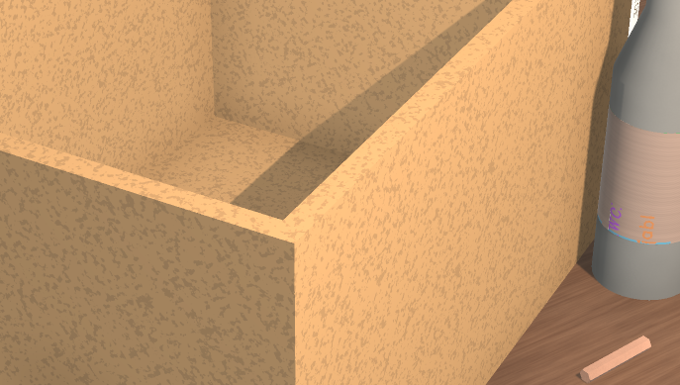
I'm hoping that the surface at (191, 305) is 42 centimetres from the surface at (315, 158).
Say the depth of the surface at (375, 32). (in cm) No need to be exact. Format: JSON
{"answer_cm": 107}
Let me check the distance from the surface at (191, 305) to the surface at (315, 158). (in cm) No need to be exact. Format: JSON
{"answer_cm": 43}
